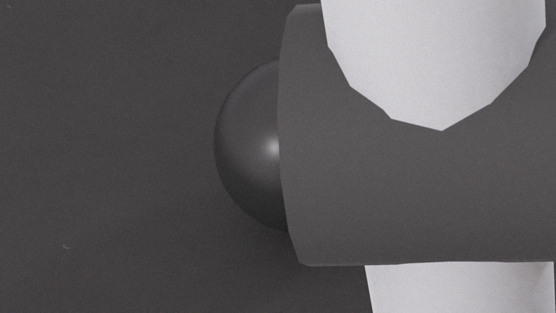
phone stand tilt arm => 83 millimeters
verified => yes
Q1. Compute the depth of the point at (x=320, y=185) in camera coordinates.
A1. 287 millimeters

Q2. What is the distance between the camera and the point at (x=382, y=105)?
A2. 281 millimeters

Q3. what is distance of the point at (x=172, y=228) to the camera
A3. 528 millimeters

